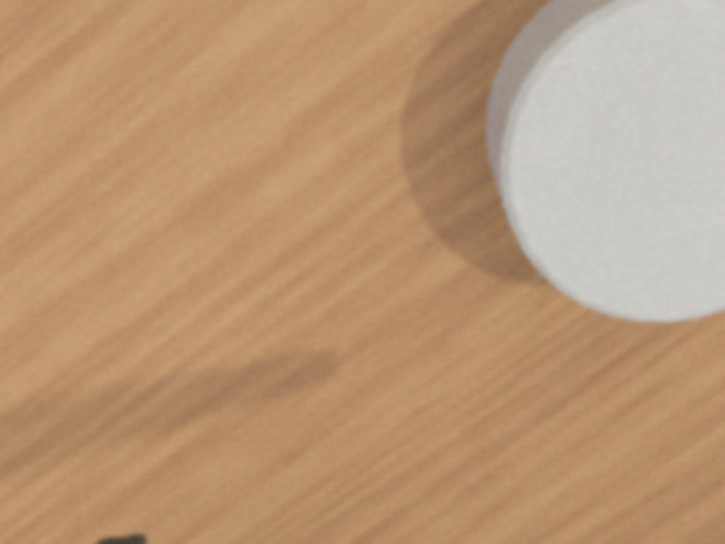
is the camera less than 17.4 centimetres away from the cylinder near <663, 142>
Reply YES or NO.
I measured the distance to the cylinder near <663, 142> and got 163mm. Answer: YES.
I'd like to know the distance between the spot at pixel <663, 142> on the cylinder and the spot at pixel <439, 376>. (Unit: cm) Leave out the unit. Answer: 6.4
